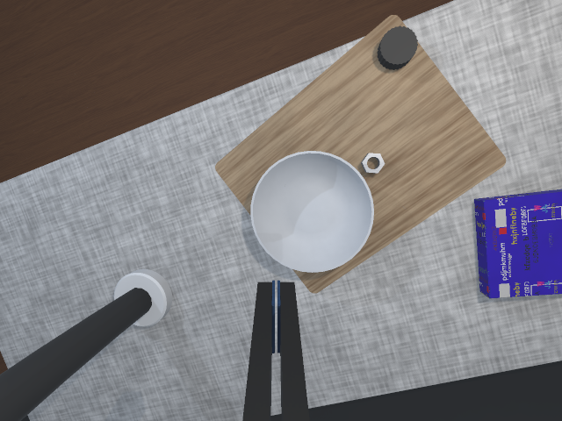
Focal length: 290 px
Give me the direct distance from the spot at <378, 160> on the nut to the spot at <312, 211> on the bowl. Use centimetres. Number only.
11.4
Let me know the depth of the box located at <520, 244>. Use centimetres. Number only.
36.3
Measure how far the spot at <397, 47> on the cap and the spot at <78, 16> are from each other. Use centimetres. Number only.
160.9
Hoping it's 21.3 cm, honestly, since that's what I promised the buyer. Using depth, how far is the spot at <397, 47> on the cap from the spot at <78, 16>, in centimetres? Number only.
160.9
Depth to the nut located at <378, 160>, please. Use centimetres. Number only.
38.6
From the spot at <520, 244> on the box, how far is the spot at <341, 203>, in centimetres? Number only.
22.6
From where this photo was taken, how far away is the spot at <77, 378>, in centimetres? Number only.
51.2
